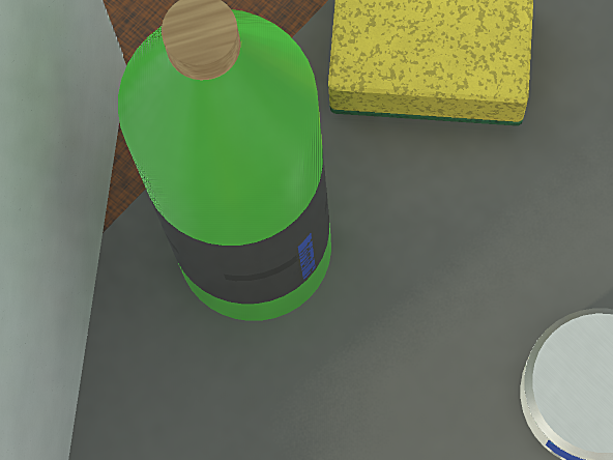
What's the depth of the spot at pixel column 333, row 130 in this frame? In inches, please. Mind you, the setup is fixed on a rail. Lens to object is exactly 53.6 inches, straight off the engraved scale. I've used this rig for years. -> 53.6
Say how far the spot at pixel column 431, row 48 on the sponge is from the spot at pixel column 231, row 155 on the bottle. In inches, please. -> 14.7
